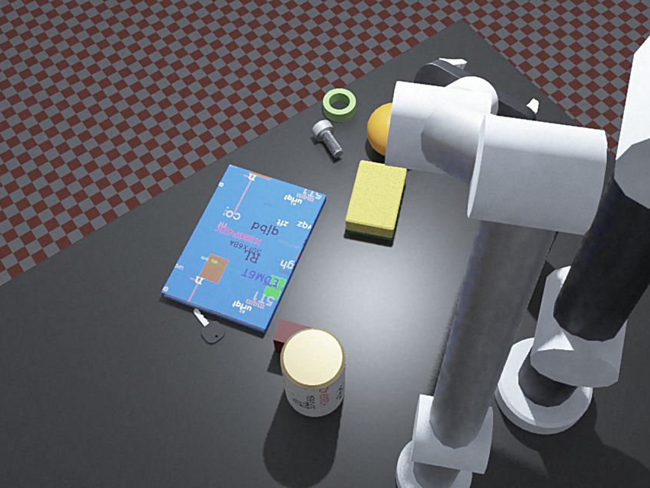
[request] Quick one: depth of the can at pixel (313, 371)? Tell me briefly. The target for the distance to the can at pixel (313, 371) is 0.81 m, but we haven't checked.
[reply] 0.894 m from the camera.
